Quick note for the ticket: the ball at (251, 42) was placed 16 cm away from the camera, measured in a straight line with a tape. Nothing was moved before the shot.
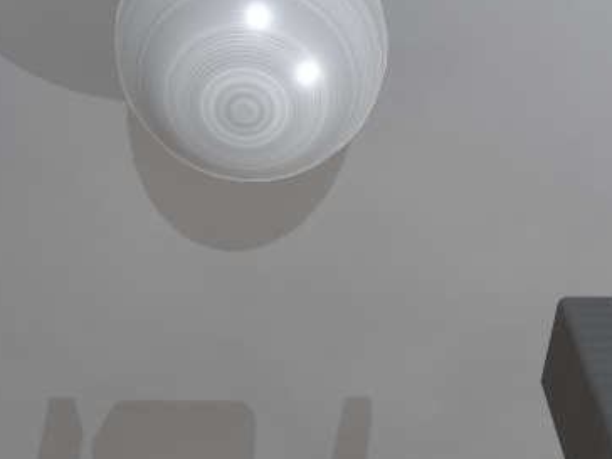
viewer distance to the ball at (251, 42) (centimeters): 16
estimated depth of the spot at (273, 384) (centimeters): 31.4
